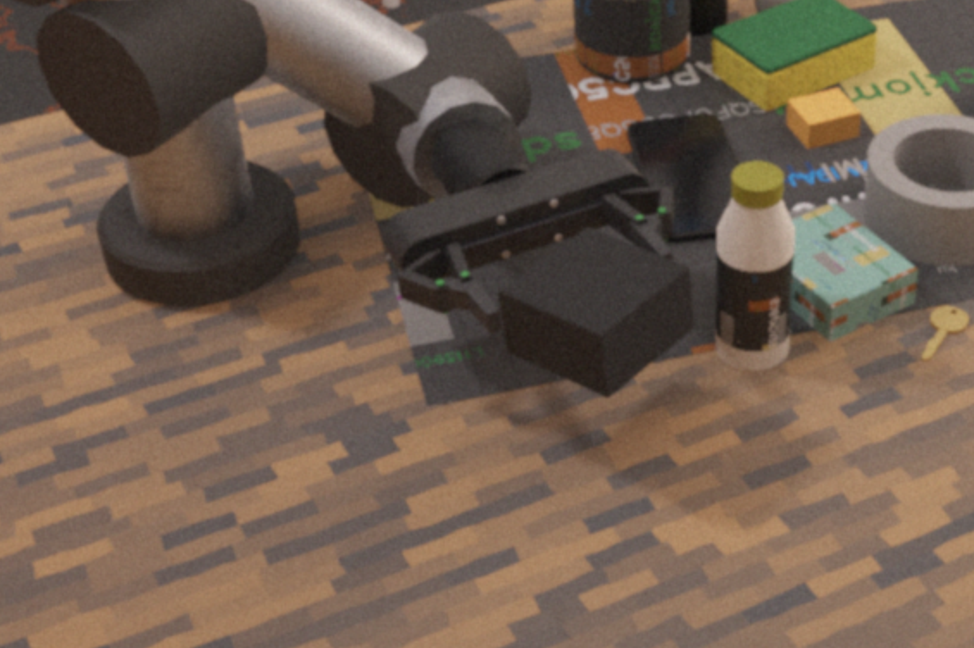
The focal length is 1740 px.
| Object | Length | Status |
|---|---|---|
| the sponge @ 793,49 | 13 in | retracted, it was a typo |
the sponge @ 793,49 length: 4.8 in
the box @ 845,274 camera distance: 43 in
